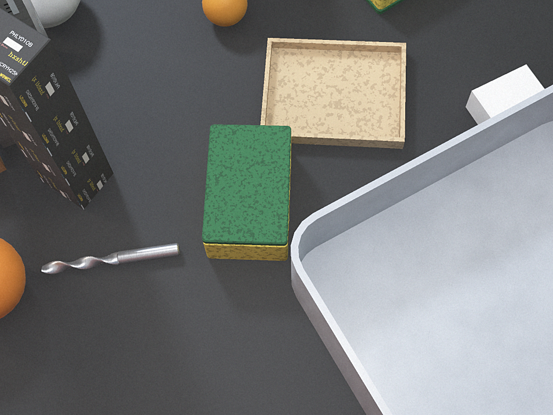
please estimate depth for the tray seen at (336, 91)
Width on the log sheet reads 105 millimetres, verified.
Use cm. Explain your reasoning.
True size = 10.5 cm (as stated)
Edges: (263, 90), (404, 95)
Size in pixels = sqrt((404 - 263)**2 + (95 - 90)**2) = 141 px
Focal length ~ 860 px
Depth = focal length * true size / size in pixels = 860 * 10.5 / 141 = 64.0 cm
